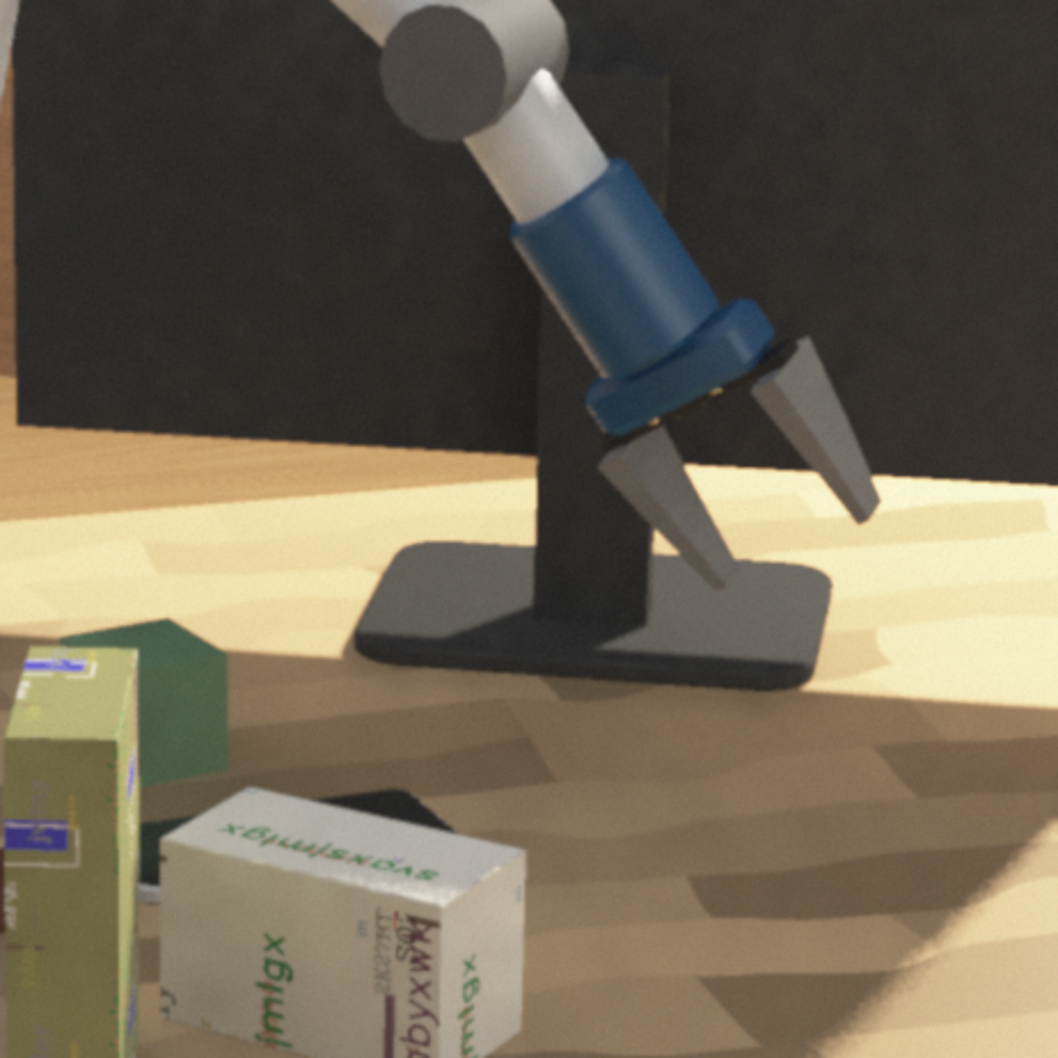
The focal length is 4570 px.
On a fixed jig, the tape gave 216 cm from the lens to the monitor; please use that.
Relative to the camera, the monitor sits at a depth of 216 cm.
